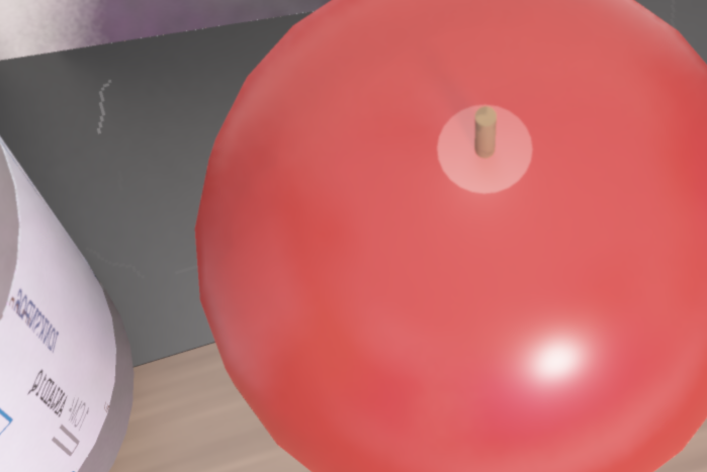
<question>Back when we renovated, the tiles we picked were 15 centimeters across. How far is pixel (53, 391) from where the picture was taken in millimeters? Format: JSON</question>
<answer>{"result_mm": 231}</answer>
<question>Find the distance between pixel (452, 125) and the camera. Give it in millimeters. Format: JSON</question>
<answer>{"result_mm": 208}</answer>
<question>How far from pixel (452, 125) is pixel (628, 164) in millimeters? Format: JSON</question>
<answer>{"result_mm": 22}</answer>
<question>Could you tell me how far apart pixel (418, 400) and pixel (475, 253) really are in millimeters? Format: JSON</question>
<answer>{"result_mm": 20}</answer>
